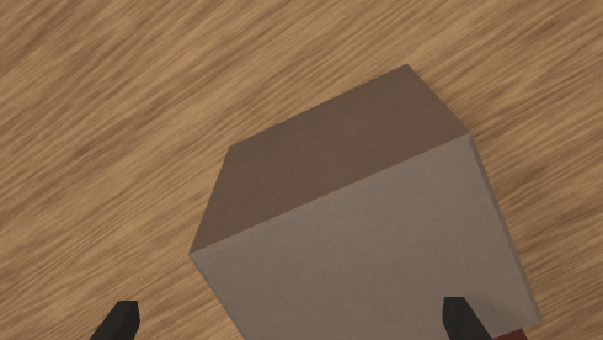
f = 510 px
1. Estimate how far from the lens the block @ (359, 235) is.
Maybe 11.1 centimetres.
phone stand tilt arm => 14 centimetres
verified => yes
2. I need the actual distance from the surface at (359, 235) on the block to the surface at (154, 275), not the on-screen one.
11.8 centimetres or so.
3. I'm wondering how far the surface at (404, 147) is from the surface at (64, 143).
12.6 centimetres or so.
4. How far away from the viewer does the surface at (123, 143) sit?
17.9 centimetres, roughly.
